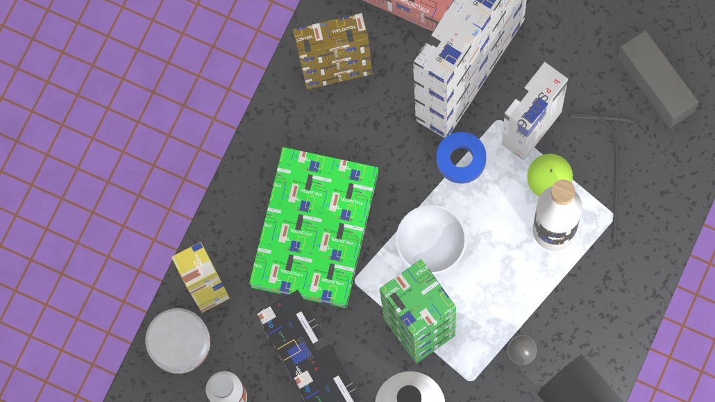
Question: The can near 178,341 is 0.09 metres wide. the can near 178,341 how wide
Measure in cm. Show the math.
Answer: Physical size: about 9.0 cm, as given
Answer: 9.0 cm
